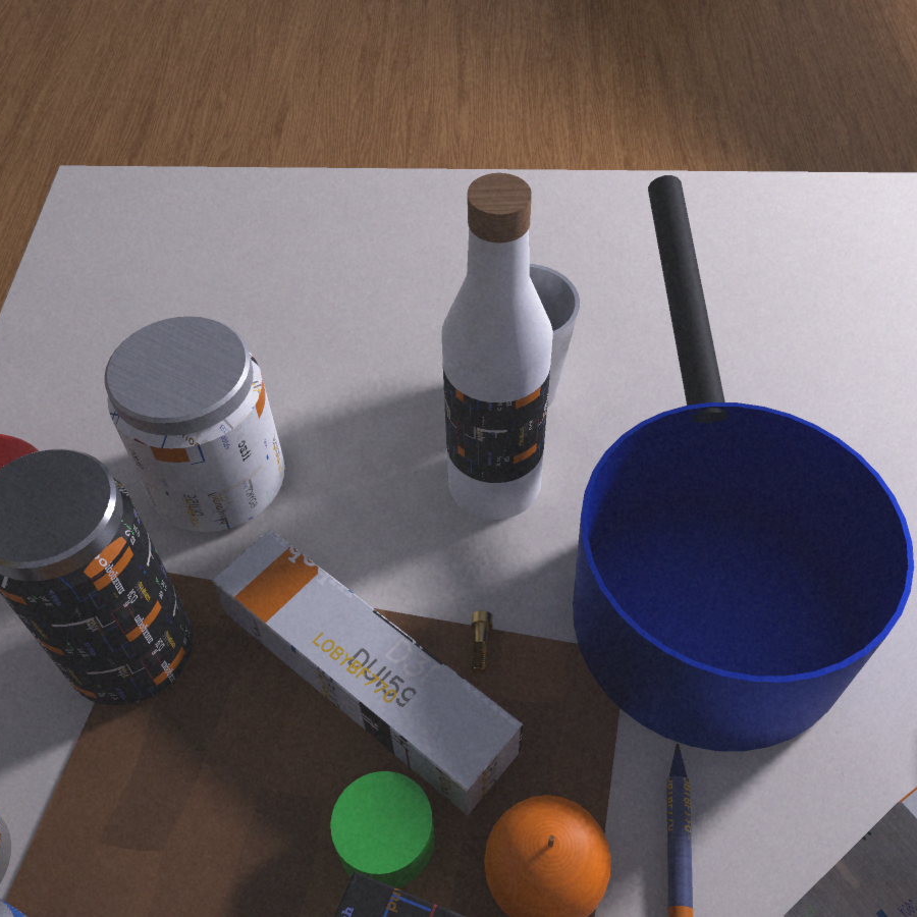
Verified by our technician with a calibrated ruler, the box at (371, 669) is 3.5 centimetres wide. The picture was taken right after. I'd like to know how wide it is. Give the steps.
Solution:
Actual span ≈ 3.5 cm (your figure)
There's nothing to calculate: the width is 3.5 cm.
